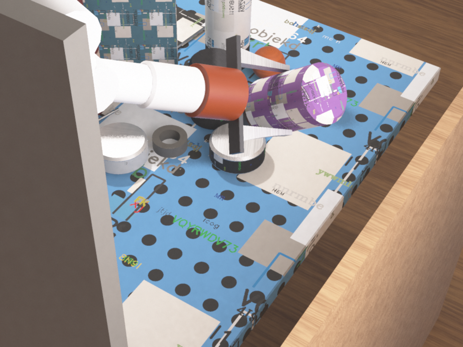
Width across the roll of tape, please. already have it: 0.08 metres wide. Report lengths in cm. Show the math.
Real span = 8.0 cm (given)
Answer: 8.0 cm
